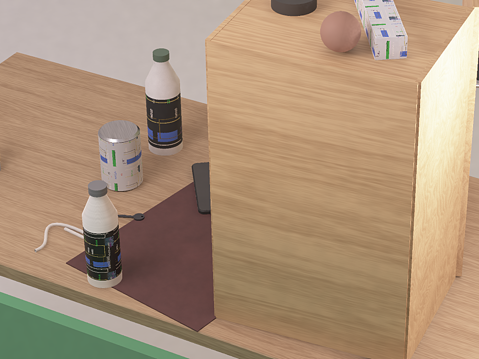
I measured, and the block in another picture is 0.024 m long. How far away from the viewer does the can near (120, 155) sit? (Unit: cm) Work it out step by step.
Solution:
Actual size ≈ 12.8 cm
Opposite edges: (118, 120), (123, 191)
Apparent size = √((123 − 118)² + (191 − 120)²) = 71 px
Focal length ≈ 1530 px
Depth = focal length × actual size / apparent size = 1530 × 12.8 / 71 = 275.8 cm
